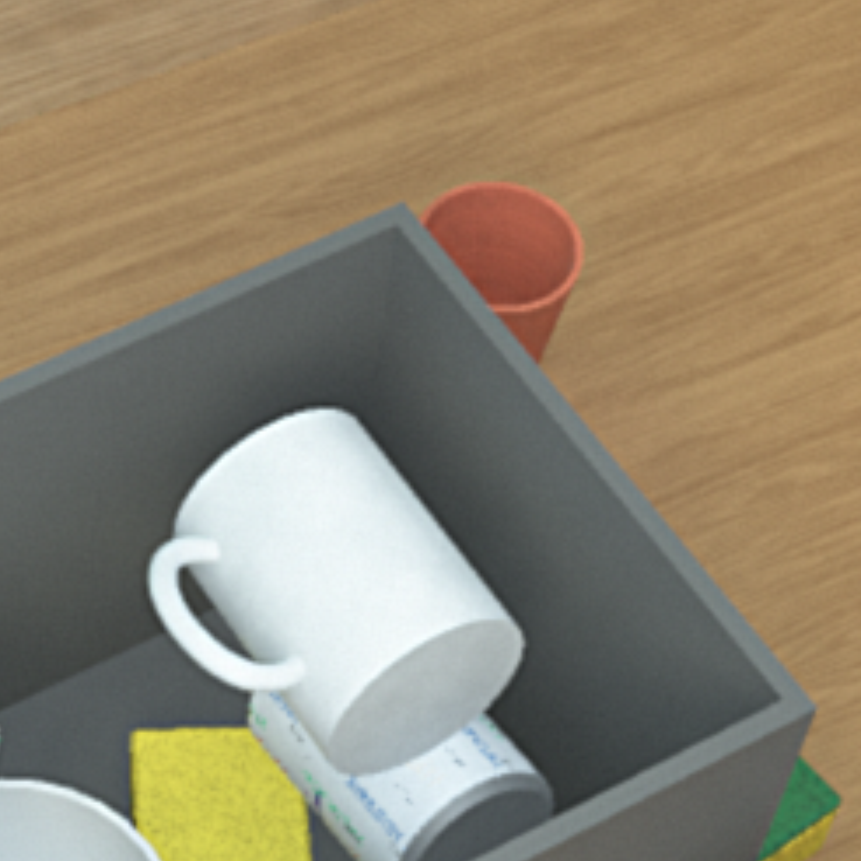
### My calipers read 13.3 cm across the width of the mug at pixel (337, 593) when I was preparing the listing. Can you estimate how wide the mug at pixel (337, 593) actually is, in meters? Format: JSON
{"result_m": 0.133}

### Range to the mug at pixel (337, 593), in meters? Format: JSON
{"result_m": 1.15}

